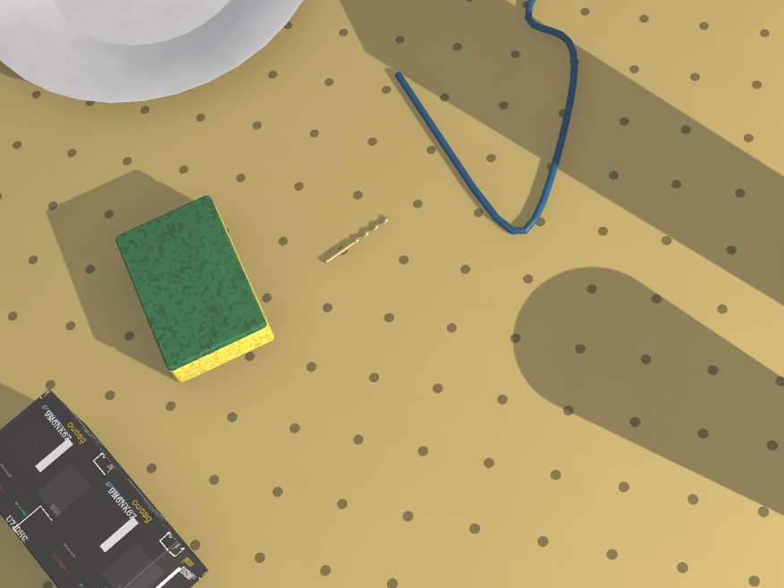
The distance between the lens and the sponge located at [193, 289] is 96 centimetres.
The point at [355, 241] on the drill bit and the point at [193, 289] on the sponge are 11 centimetres apart.
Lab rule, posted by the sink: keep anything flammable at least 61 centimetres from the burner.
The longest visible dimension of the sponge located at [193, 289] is 11 centimetres.
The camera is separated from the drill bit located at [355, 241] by 99 centimetres.
